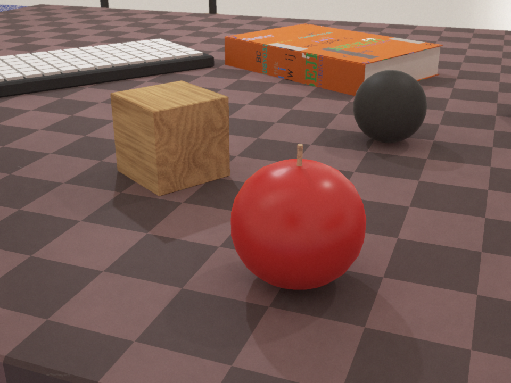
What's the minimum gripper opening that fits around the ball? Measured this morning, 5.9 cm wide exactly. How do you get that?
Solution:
Real size = 5.9 cm (given)
So the width is 5.9 cm.
